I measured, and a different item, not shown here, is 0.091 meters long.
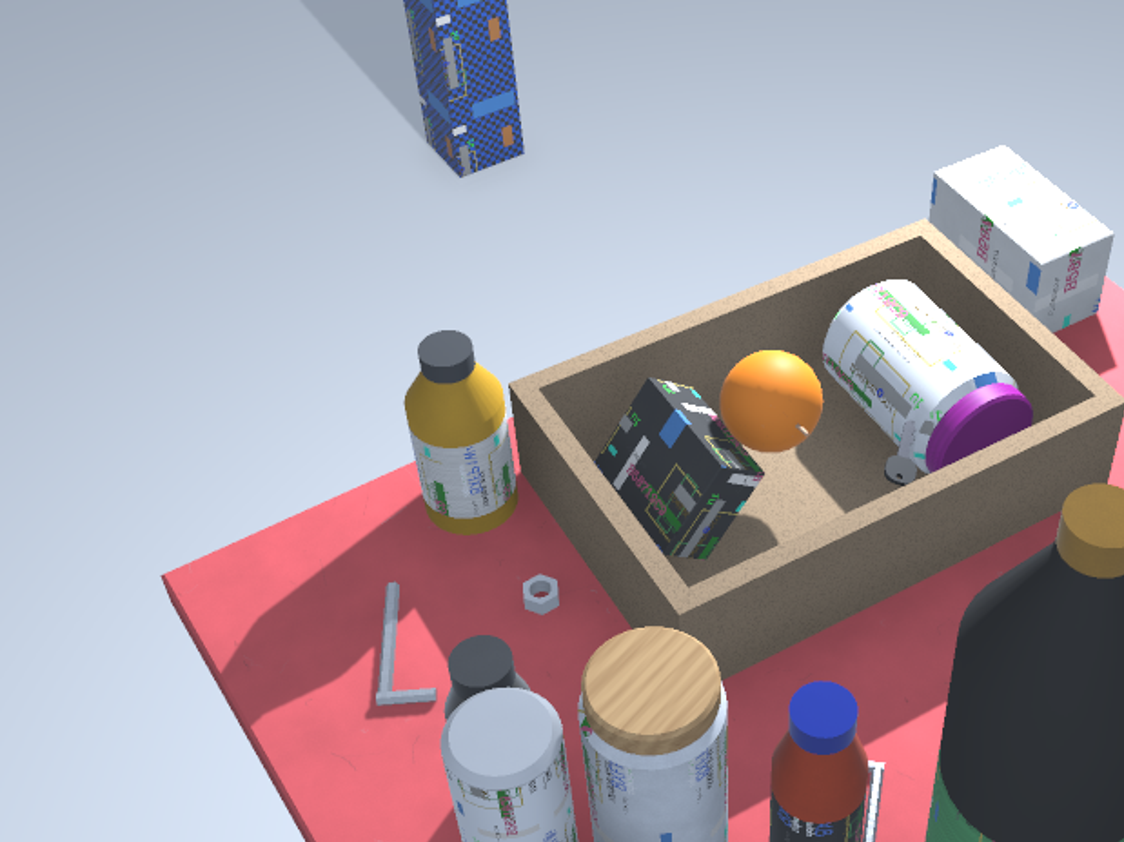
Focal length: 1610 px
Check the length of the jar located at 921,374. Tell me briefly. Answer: It's 0.126 meters long.
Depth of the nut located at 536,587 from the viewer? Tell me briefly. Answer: Roughly 0.924 meters from the viewpoint.
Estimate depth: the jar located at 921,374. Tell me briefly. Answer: About 0.951 meters from the camera.
